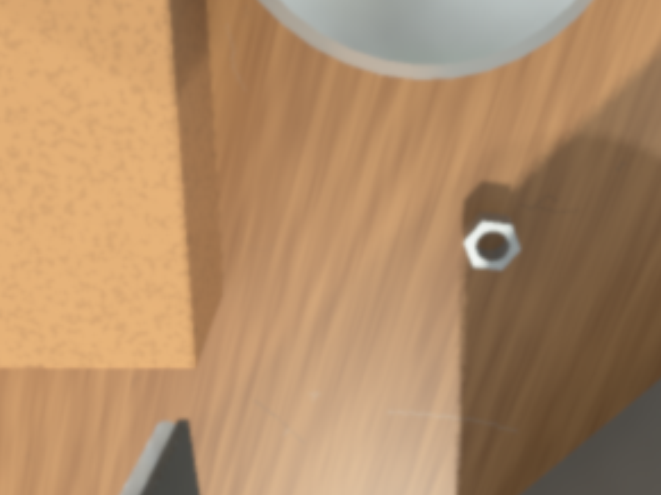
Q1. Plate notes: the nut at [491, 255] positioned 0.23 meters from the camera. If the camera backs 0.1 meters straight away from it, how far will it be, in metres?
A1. 0.33 meters

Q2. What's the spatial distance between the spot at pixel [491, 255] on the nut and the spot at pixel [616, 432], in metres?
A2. approx. 0.068 meters

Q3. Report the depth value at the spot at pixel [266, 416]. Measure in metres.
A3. approx. 0.26 meters

